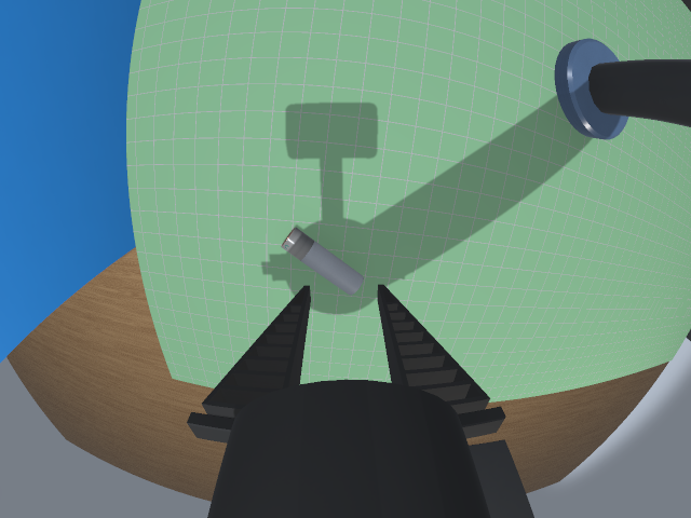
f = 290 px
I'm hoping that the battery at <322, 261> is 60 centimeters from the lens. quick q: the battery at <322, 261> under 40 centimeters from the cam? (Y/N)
Y.

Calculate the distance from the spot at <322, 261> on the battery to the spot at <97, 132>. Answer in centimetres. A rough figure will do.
About 60 centimeters apart.

